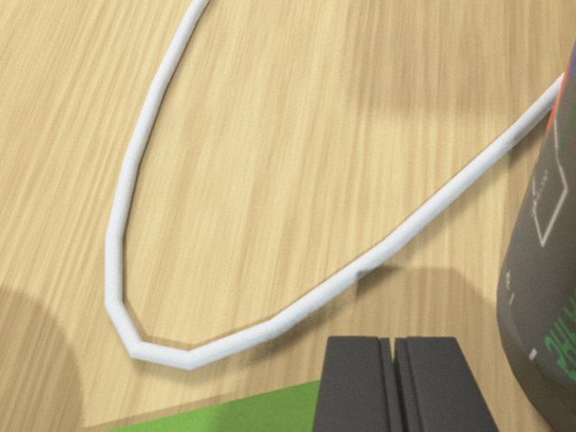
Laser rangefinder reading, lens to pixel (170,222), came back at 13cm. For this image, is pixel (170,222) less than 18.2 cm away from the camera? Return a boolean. true
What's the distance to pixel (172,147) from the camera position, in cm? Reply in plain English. Along the camera's viewing axis, pixel (172,147) is 13.9 cm out.
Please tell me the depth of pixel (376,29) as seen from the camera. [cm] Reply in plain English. Relative to the camera, pixel (376,29) sits at a depth of 14.7 cm.
